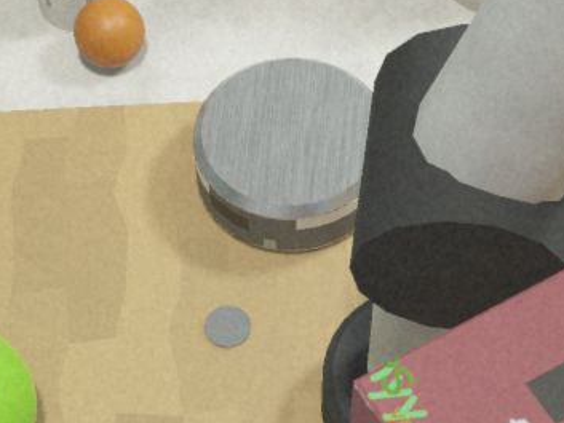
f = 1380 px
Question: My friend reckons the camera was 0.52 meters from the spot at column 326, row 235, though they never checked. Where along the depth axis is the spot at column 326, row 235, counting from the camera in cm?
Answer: 59.5 cm

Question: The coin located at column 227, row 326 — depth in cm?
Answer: 58.4 cm

